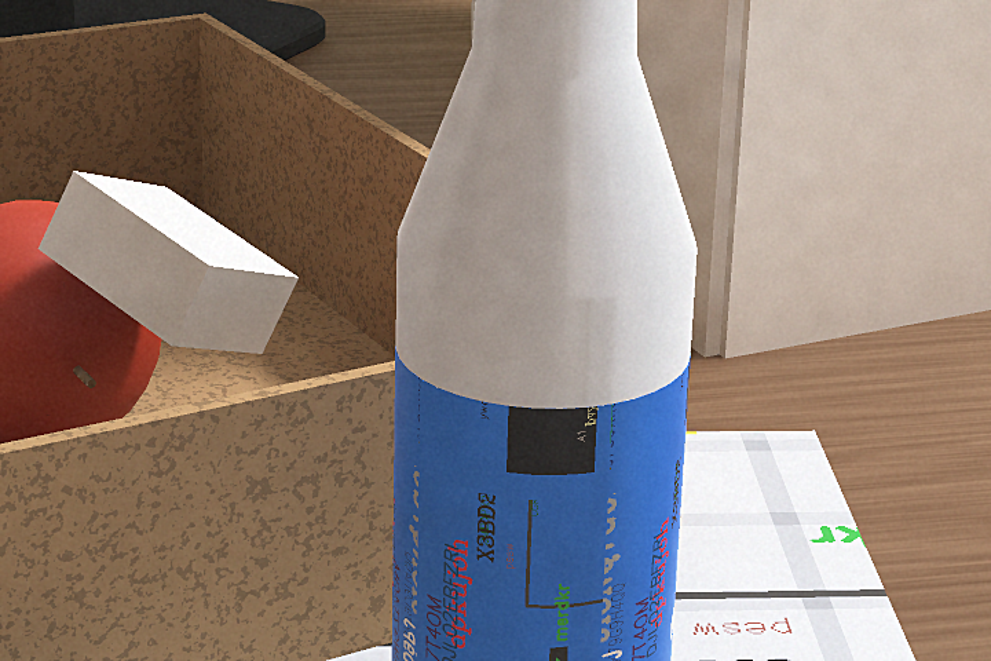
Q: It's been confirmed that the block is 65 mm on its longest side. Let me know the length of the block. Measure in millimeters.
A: 65 mm
